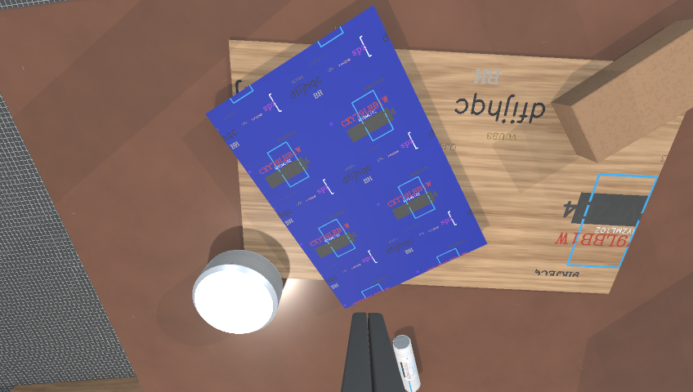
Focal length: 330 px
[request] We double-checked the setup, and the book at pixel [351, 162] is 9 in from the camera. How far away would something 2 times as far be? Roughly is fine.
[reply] 18 in
